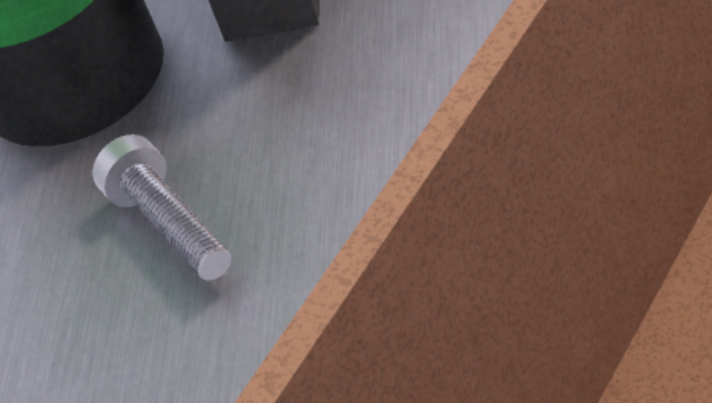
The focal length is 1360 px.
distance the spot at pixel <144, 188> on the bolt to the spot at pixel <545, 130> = 15.8 centimetres.
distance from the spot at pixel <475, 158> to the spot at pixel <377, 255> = 2.8 centimetres.
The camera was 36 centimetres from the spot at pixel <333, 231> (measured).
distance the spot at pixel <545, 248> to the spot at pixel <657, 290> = 8 centimetres.
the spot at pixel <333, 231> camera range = 36 centimetres.
